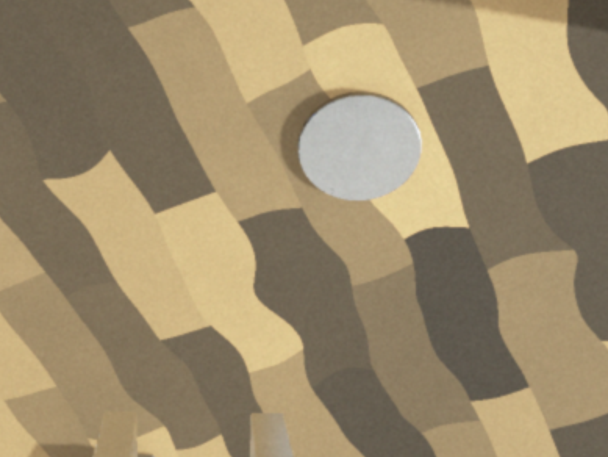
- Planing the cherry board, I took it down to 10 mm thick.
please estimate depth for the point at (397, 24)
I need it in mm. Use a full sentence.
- The point at (397, 24) sits 180 mm from the camera.
